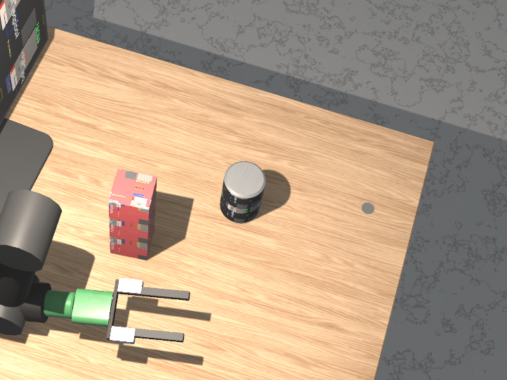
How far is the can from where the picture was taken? Around 1.99 m
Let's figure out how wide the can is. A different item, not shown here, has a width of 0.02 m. Around 0.07 m
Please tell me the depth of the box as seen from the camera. Around 1.87 m
